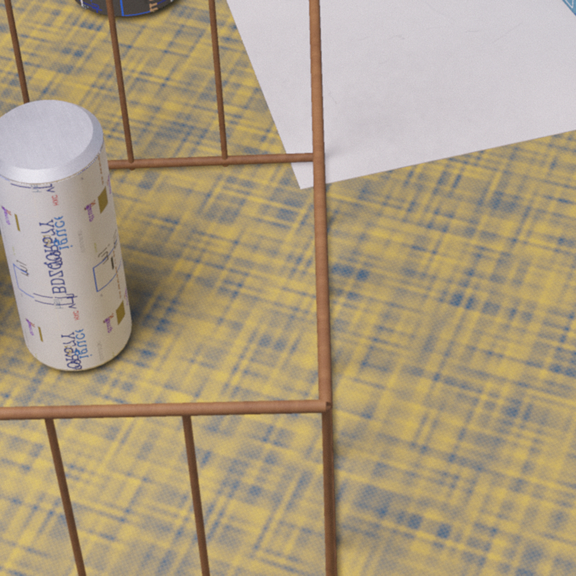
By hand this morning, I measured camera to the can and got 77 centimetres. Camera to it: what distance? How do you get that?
Distance from the camera = 77.0 cm, as given
There's nothing to calculate: the depth is 77.0 cm.
